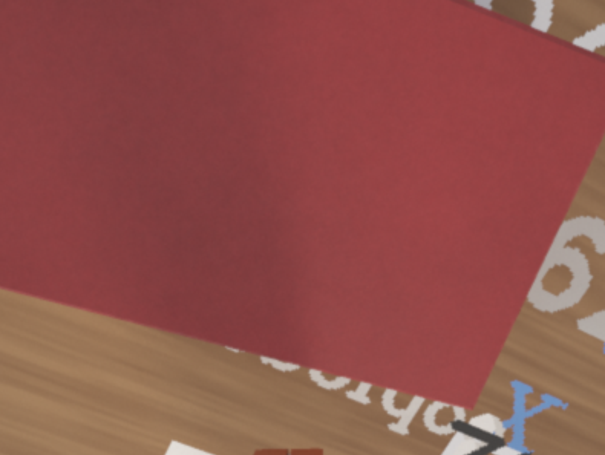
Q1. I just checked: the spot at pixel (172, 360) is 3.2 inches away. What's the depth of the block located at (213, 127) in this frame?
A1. 1.8 inches

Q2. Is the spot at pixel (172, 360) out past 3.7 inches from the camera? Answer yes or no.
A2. no

